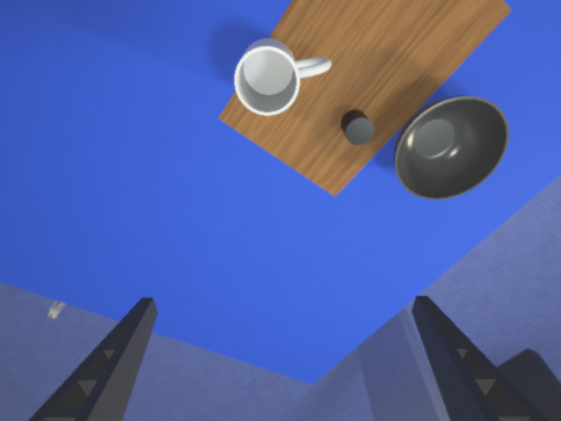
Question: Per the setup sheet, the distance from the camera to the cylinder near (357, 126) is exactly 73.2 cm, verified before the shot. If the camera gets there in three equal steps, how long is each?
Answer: 24.4 cm.

